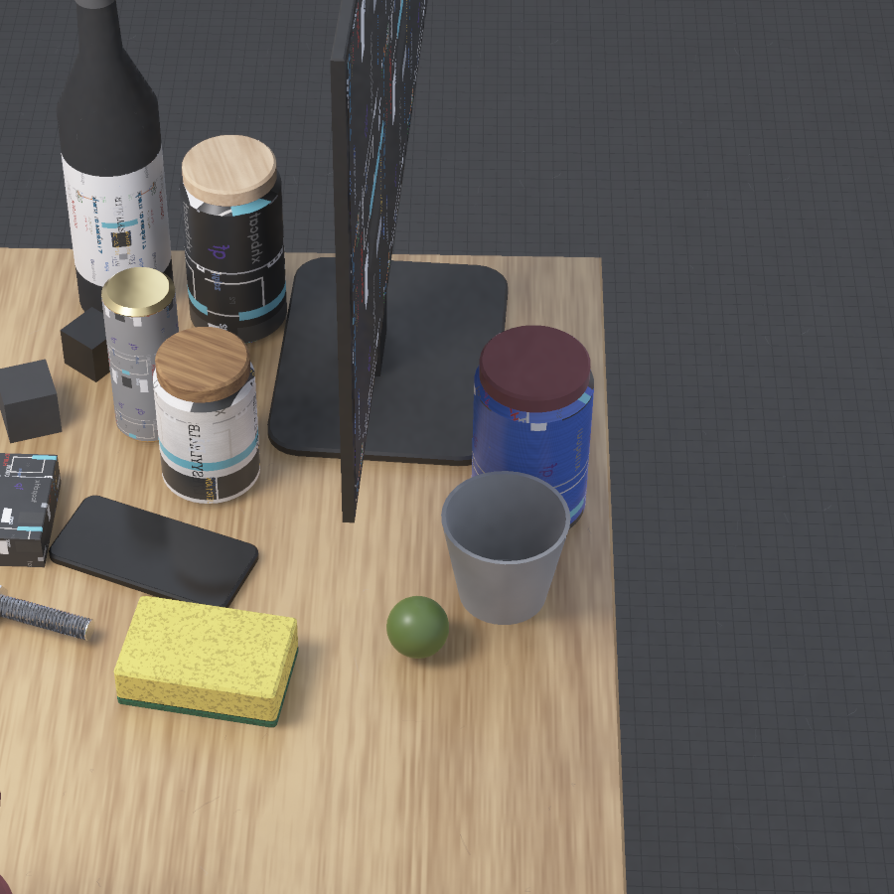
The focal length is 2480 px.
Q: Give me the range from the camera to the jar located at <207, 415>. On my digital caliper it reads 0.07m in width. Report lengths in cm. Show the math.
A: Real size = 7.0 cm, as given
Endpoints: (157, 418), (256, 411)
Size in the image = √((256 − 157)² + (418 − 411)²) = 99 px
Depth = focal length × real size / size in the image = 2480 × 7.0 / 99 = 175.4 cm
